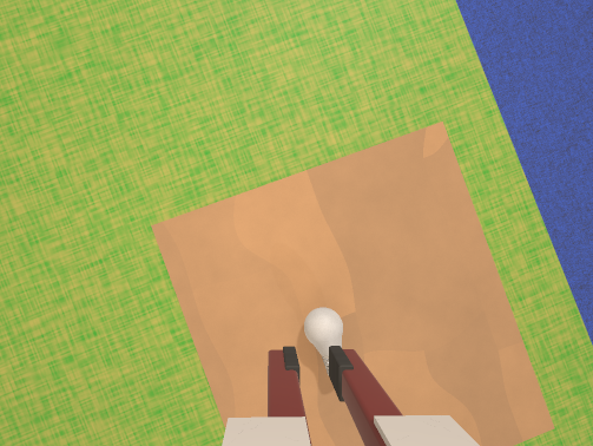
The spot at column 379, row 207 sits 0.28 metres from the camera.
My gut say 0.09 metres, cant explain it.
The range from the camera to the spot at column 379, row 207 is 0.28 metres.
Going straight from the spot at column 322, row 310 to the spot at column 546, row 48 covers 1.37 metres.
